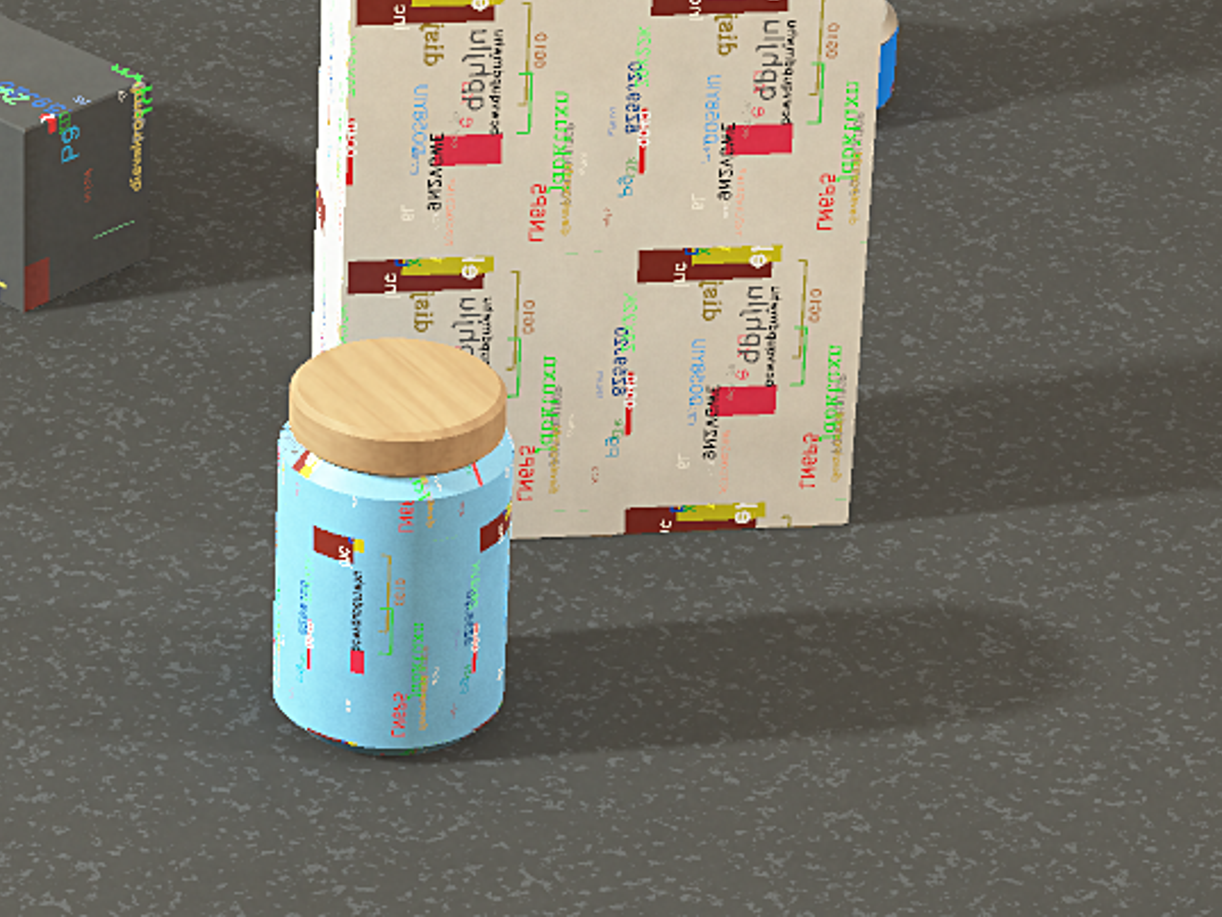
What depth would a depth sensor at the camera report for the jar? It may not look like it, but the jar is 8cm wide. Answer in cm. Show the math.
Real size ≈ 8.0 cm (your figure)
Opposite edges: (276, 544), (508, 550)
Size in the image = √((508 − 276)² + (550 − 544)²) = 232 px
Focal length ≈ 6170 px
Depth = focal length × real size ÷ size in the image = 6170 × 8.0 ÷ 232 = 212.8 cm
